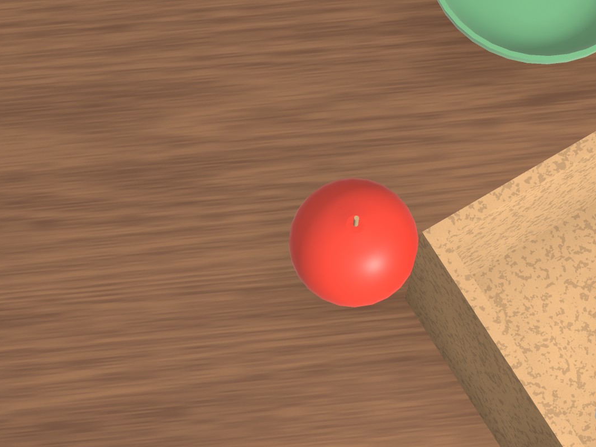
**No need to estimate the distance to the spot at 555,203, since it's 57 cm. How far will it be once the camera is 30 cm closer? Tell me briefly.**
Going by the figure you gave, it's 27 cm.

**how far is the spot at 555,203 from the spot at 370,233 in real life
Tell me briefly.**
7 cm

